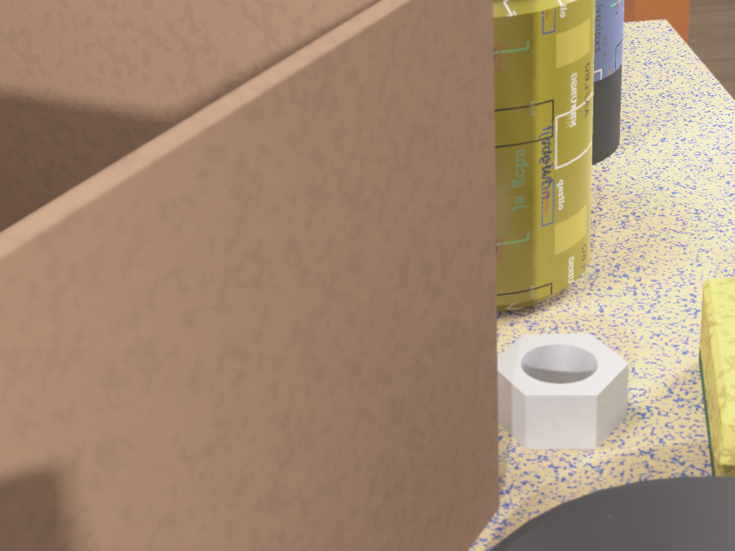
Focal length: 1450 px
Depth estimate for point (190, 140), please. Maybe 256 millimeters.
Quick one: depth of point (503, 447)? Close to 465 millimeters.
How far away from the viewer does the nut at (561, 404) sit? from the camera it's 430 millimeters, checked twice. 430 millimeters.
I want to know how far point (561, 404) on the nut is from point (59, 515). I get 228 millimeters.
